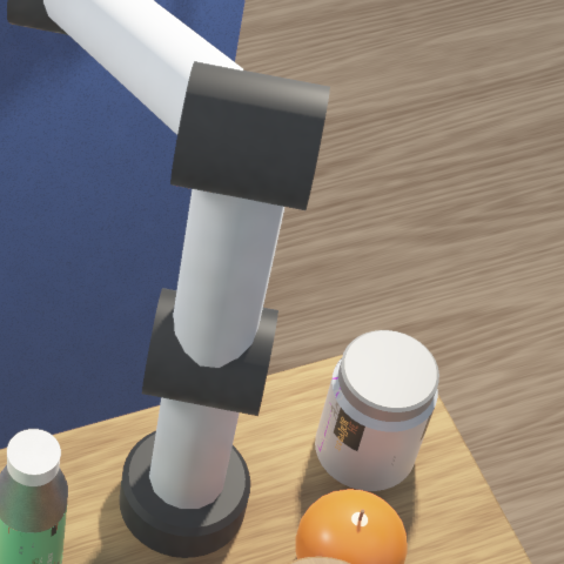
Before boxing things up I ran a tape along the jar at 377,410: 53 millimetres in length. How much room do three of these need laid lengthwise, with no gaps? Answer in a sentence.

That would be 159 millimetres.

